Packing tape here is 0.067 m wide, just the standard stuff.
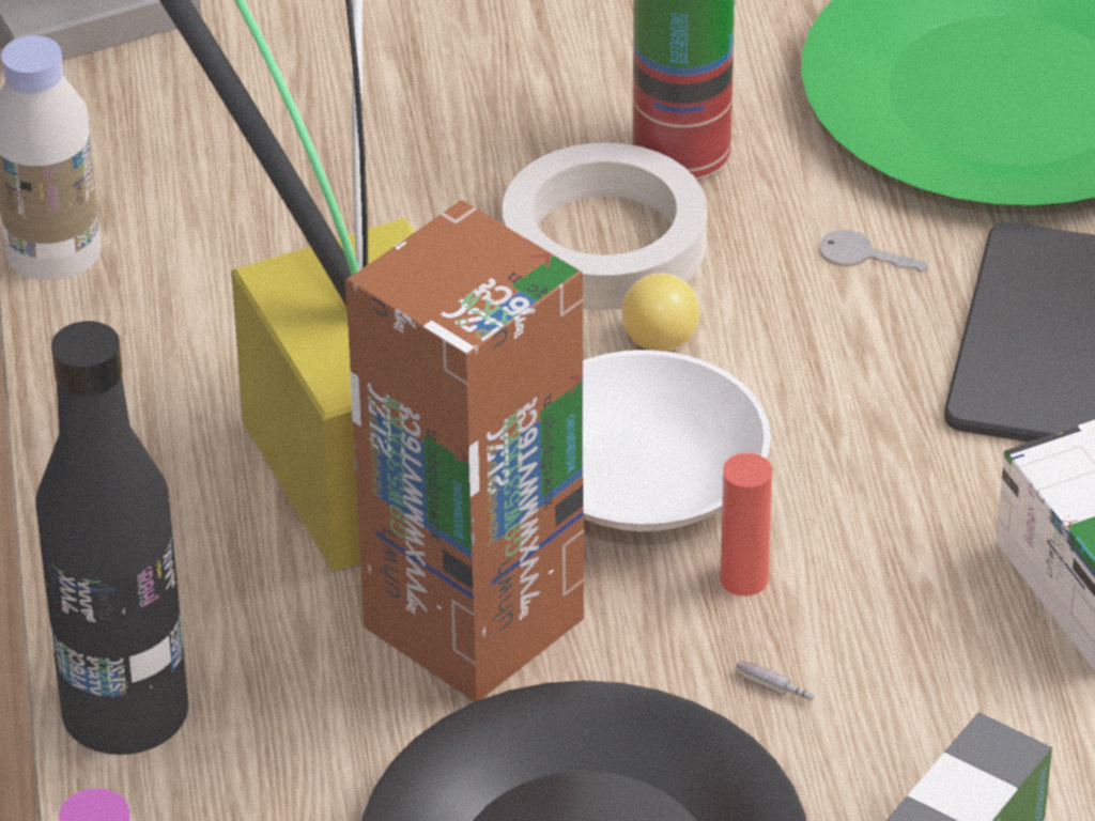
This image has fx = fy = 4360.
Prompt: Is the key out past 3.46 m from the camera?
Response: No

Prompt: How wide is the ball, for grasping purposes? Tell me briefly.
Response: In reality, the ball is 0.04 m wide.

